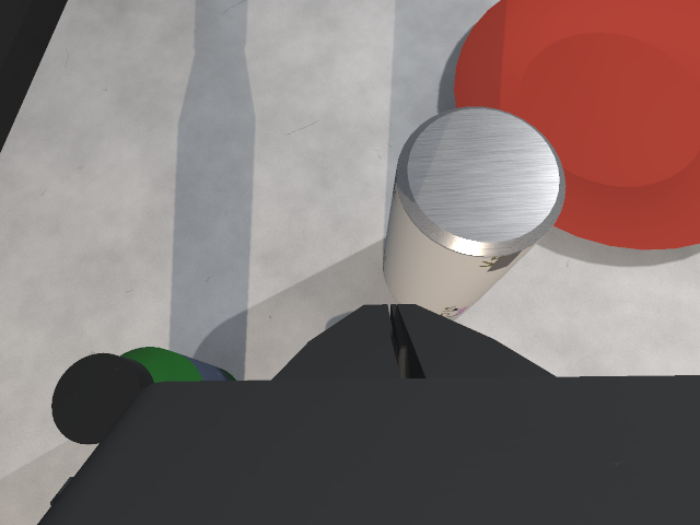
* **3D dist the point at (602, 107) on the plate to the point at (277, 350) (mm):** 276
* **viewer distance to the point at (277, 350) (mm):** 281
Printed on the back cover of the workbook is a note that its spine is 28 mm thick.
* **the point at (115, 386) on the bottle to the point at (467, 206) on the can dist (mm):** 141
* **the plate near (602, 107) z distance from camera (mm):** 326
